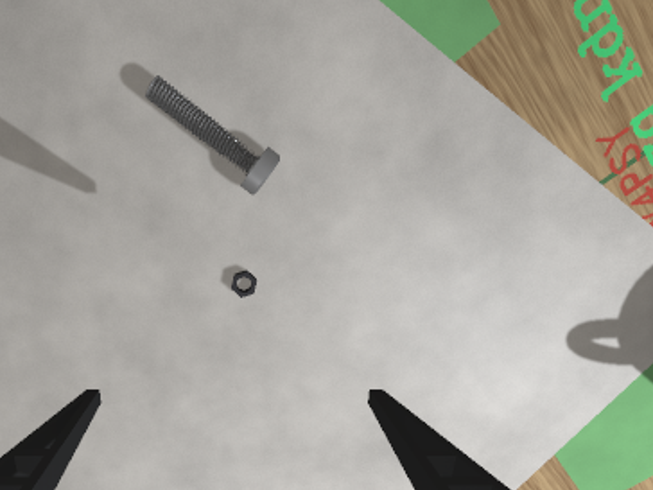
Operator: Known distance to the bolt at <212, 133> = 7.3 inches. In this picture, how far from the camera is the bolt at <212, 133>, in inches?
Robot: 7.3
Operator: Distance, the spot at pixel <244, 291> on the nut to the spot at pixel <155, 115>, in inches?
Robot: 3.8
